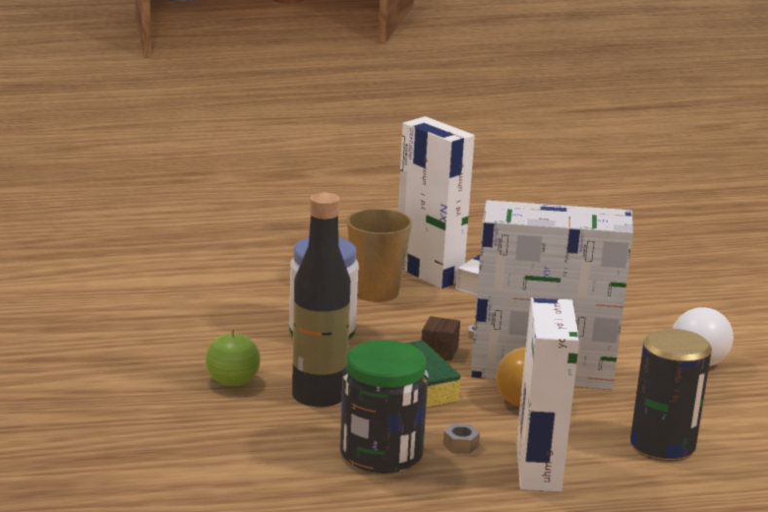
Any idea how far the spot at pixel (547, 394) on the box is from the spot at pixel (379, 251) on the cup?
0.44 m.
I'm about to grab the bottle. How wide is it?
0.06 m.
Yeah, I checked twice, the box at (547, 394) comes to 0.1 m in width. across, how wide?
0.1 m.
